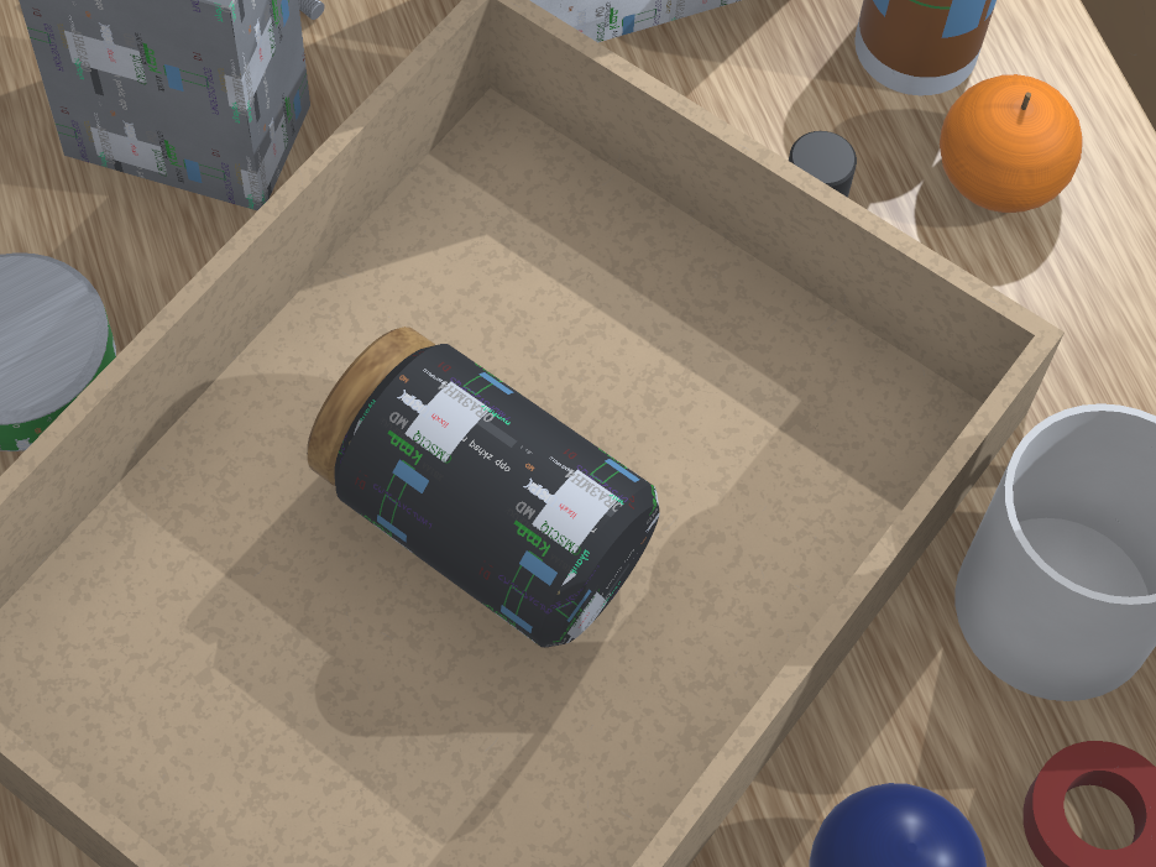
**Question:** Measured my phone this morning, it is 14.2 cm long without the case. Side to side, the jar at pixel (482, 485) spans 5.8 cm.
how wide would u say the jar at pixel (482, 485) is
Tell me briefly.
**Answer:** It's 5.8 cm, as stated.

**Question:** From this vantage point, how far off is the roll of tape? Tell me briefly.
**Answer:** The camera is 68.4 cm from the roll of tape.

